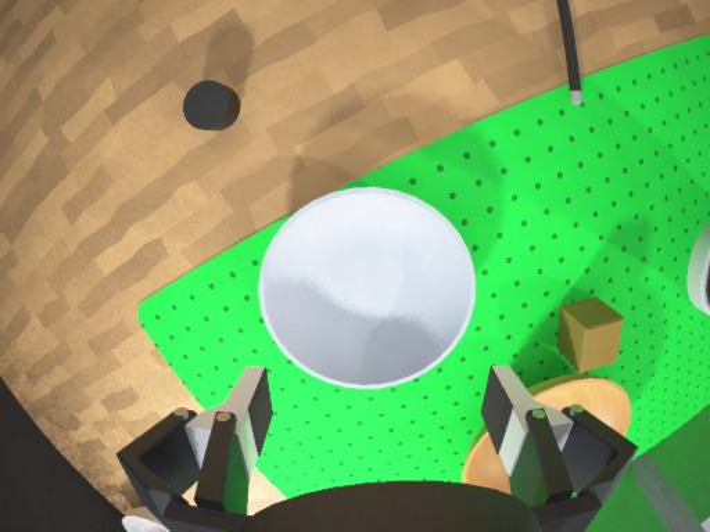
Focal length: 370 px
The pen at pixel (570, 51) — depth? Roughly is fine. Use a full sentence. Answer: The camera is separated from the pen at pixel (570, 51) by 17 cm.
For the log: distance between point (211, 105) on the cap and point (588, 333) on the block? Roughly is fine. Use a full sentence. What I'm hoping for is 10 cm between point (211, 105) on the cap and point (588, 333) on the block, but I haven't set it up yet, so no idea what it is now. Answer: Going straight from point (211, 105) on the cap to point (588, 333) on the block covers 26 cm.
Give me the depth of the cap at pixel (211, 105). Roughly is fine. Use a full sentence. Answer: The cap at pixel (211, 105) has a depth from the camera of 18 cm.
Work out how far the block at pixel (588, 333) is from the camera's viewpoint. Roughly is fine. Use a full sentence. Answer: The camera is separated from the block at pixel (588, 333) by 19 cm.
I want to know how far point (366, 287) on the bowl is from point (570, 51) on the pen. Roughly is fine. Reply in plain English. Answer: Straight-line distance, point (366, 287) on the bowl to point (570, 51) on the pen: 20 cm.
